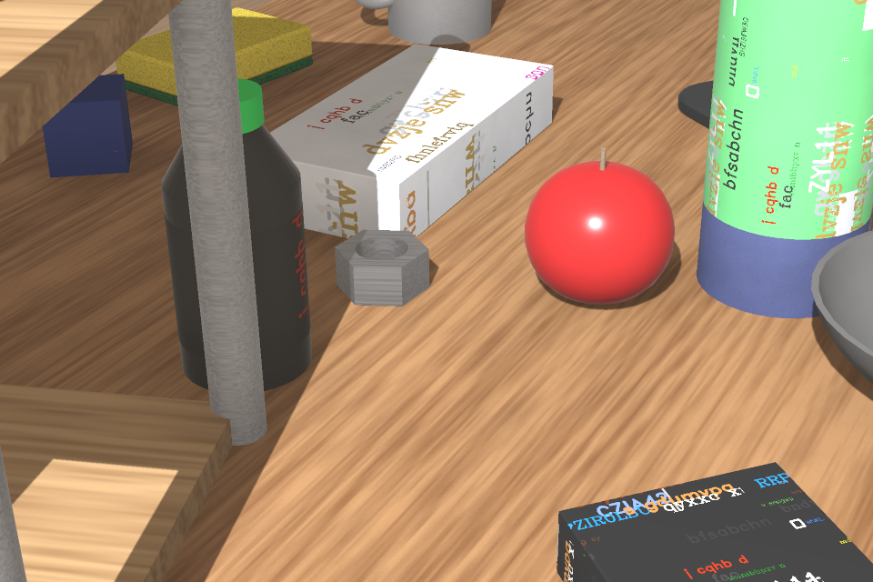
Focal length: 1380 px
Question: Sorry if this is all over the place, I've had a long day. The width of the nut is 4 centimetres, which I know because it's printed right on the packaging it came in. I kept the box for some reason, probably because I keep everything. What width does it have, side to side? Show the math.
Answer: Physical size ≈ 4.0 cm (your figure)
Answer: 4.0 cm
